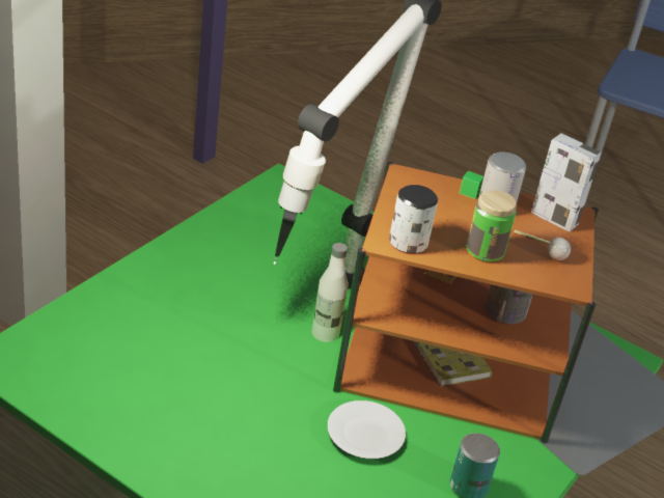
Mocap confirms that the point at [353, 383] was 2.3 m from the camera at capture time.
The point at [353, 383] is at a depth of 2.3 m.
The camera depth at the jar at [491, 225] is 2.05 m.
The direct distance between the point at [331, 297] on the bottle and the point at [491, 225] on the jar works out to 0.43 m.
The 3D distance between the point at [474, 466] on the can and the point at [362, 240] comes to 0.65 m.
